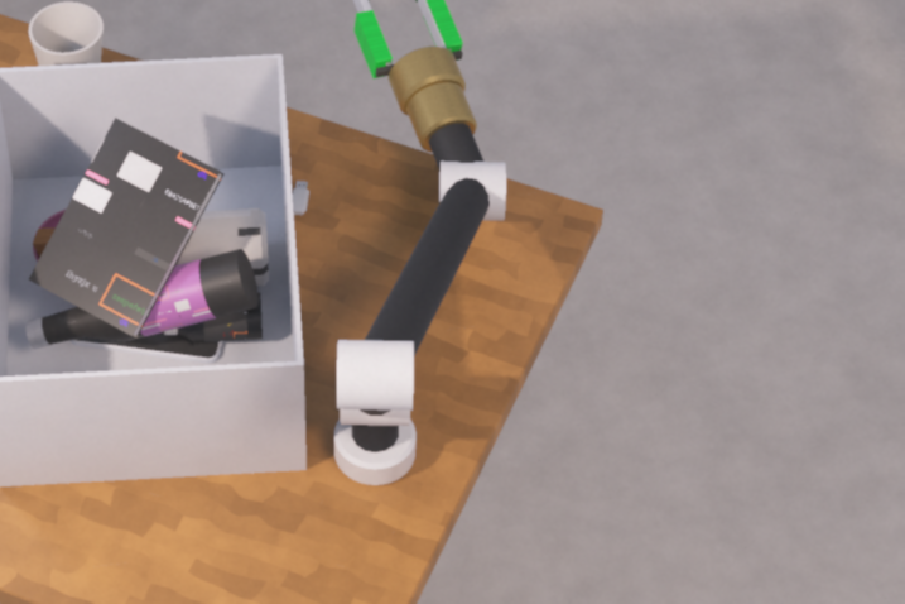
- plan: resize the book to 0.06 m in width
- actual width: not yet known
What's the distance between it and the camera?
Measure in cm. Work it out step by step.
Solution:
True size ≈ 12.7 cm
Edge pixels: (72, 197), (180, 255)
Apparent size = √((180 − 72)² + (255 − 197)²) = 123 px
Focal length ≈ 2410 px
Distance from the camera = focal length × true size / apparent size = 2410 × 12.7 / 123 = 248.8 cm
